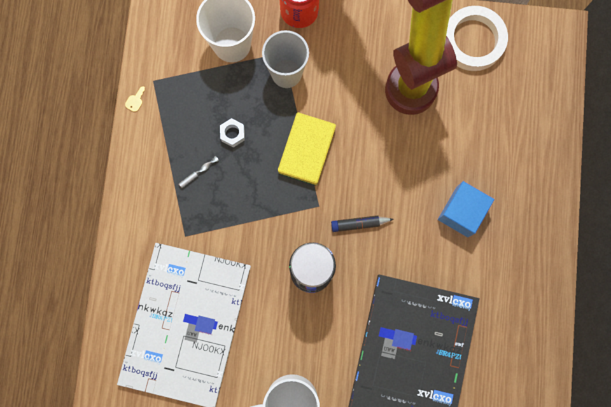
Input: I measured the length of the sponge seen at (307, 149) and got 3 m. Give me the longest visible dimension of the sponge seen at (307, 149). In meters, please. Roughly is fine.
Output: I think there's been a mix-up: it looks like 0.11 m, not 3 m.
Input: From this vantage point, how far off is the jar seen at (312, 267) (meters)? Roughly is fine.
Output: 1.11 m
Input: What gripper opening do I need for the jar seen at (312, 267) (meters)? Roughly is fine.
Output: 0.07 m
